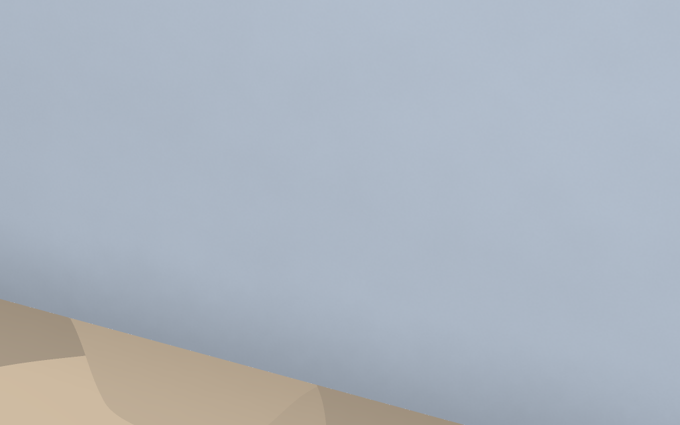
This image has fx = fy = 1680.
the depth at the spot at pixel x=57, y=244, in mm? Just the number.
582
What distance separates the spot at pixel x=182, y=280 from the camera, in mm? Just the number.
568
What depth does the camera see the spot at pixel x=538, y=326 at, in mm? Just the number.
523
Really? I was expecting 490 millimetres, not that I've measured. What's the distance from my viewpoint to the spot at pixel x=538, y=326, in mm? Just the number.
523
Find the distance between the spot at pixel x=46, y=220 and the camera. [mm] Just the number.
579
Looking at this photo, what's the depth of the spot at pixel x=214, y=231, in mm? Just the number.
553
